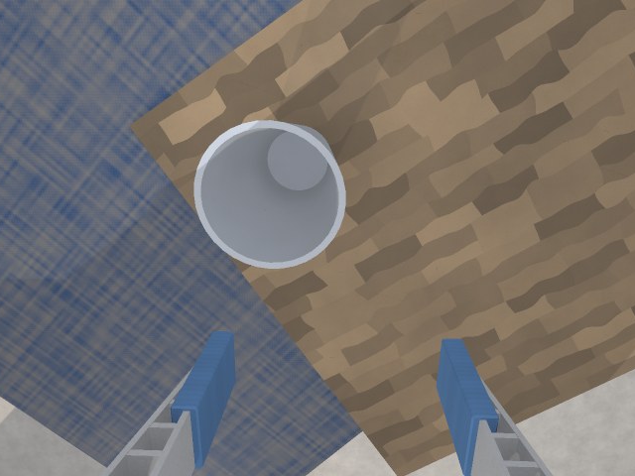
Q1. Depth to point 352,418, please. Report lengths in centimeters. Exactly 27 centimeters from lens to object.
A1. 27 centimeters

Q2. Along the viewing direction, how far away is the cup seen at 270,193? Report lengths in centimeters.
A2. about 20.3 centimeters

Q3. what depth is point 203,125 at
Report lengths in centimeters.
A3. about 21.6 centimeters

